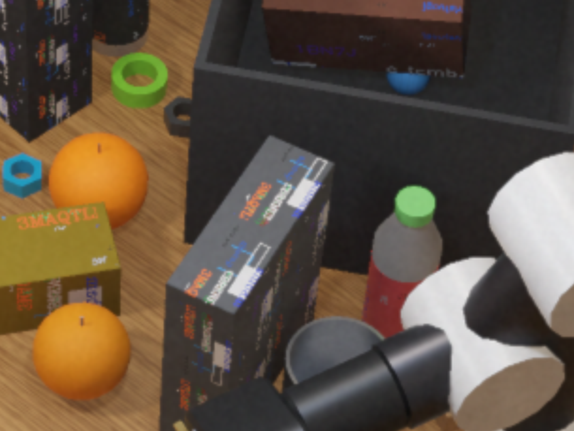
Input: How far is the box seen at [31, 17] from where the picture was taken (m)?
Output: 1.86 m
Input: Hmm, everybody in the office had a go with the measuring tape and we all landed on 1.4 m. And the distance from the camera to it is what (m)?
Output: 1.4 m
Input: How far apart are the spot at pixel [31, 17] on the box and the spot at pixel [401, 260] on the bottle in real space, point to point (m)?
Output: 0.28 m
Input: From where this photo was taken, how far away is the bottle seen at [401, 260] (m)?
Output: 1.33 m
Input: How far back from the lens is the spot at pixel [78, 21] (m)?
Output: 1.44 m
